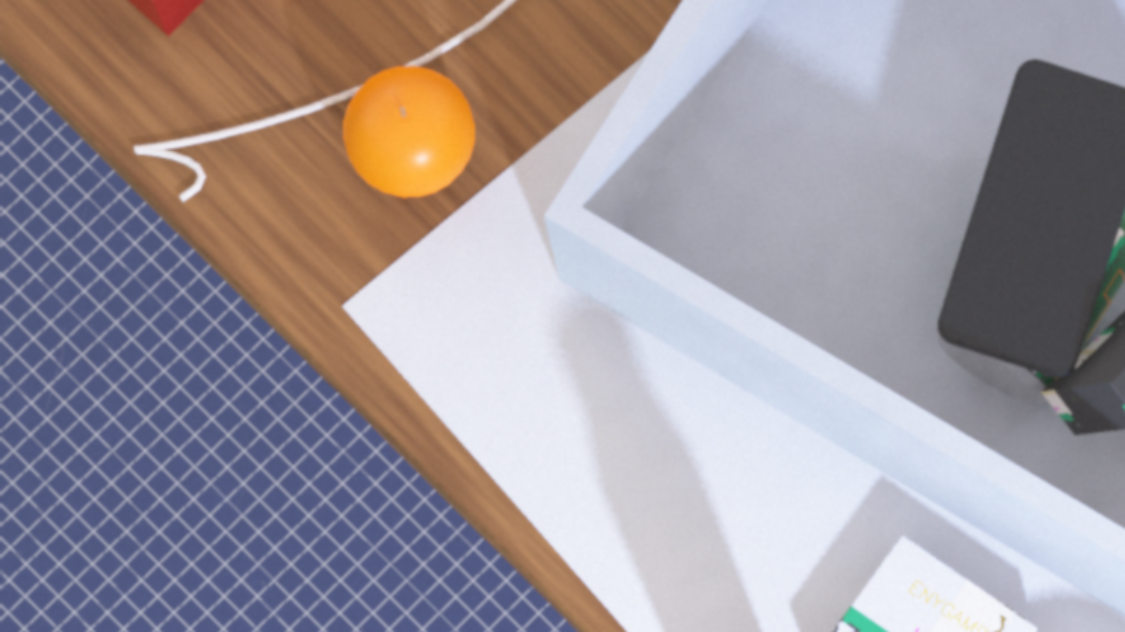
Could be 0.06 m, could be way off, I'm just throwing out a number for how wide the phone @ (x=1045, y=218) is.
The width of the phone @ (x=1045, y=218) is 0.07 m.
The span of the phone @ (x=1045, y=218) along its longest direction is 0.14 m.
